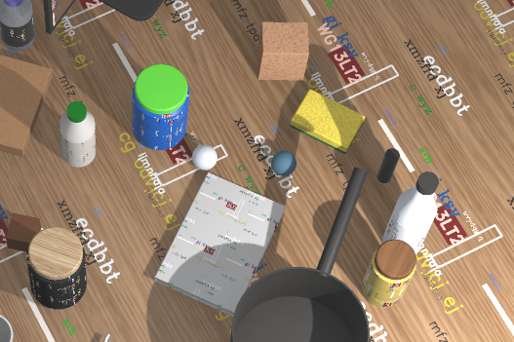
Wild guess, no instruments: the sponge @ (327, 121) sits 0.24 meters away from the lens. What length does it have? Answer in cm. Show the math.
Distance from the camera ≈ 254.9 cm
Edges: (298, 107), (355, 135)
Size in pixels = √((355 - 298)² + (135 - 107)²) = 64 px
Focal length ≈ 1610 px
Actual size = distance from the camera × size in pixels / focal length = 254.9 × 64 / 1610 = 10.1 cm
